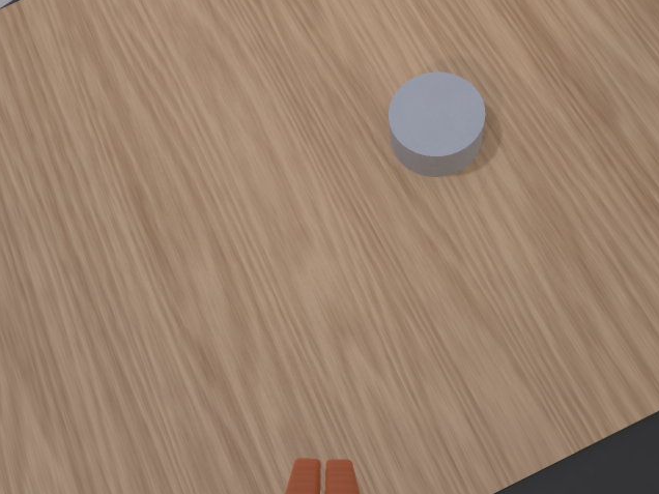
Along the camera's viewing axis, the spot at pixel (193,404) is 288 mm out.
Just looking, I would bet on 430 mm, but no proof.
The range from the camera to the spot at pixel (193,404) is 288 mm.
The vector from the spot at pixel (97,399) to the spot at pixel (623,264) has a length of 210 mm.
